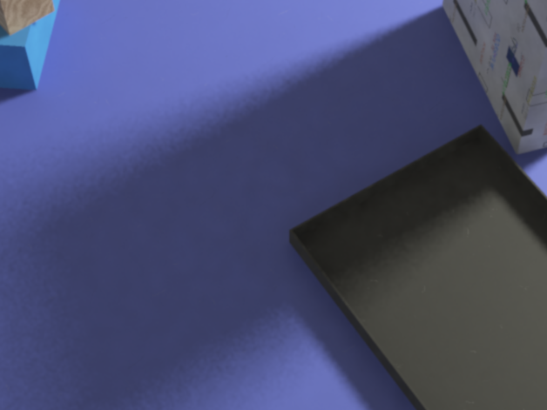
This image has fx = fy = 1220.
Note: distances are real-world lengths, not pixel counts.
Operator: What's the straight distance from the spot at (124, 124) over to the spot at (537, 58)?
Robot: ~41.4 centimeters
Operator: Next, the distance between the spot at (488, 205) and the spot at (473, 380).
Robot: ~18.5 centimeters
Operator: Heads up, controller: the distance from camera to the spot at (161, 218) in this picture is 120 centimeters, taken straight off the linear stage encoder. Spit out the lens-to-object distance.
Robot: 120 centimeters
